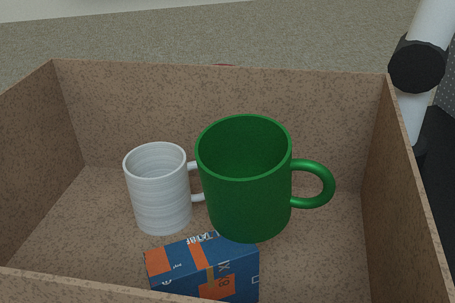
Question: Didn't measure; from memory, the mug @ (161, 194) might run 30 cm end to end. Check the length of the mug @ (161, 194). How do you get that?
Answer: Depth ≈ 46.6 cm
Edge pixels: (153, 142), (176, 232)
Apparent size = sqrt((176 - 153)^2 + (232 - 142)^2) = 93 px
Focal length ≈ 390 px
Real size = depth * apparent size / focal length = 46.6 * 93 / 390 = 11.1 cm
